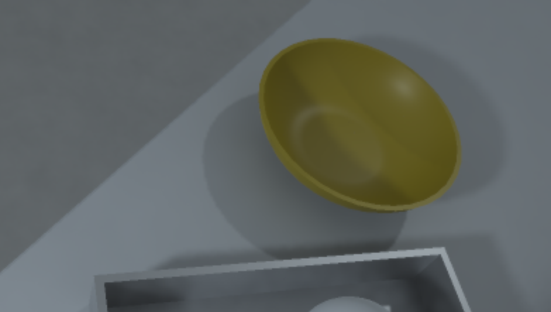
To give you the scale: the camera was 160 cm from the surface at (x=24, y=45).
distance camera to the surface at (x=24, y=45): 160 cm
